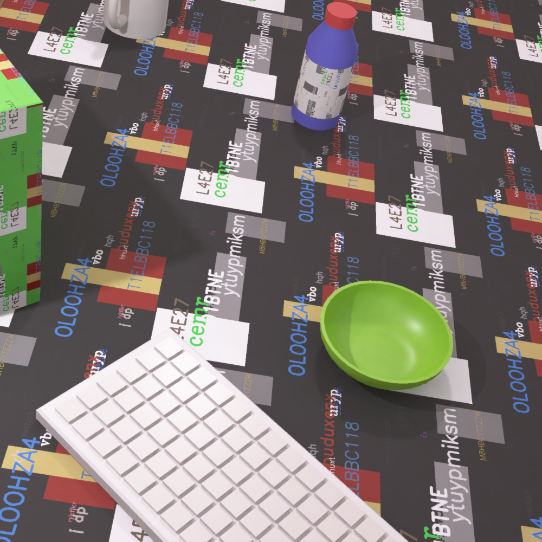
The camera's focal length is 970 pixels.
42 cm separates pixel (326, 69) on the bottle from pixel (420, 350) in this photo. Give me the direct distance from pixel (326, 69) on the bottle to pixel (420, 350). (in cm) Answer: 42 cm
